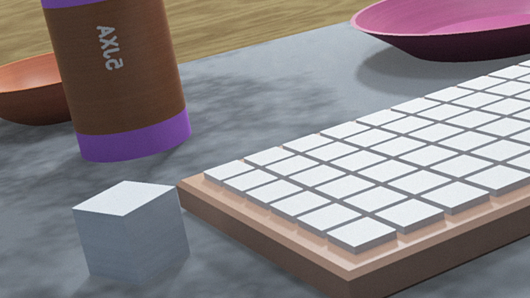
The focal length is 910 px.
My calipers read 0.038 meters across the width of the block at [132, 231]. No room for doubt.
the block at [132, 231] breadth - 0.038 meters
